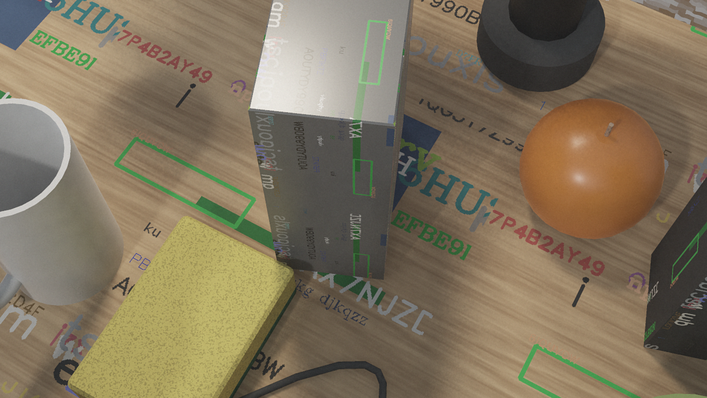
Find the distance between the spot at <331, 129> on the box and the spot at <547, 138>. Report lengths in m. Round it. around 0.16 m
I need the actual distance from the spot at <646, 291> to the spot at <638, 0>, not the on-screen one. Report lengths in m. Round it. around 1.13 m
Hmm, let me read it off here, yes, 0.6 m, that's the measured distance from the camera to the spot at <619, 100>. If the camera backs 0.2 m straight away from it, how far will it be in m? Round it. 0.8 m
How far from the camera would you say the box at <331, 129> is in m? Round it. around 0.4 m
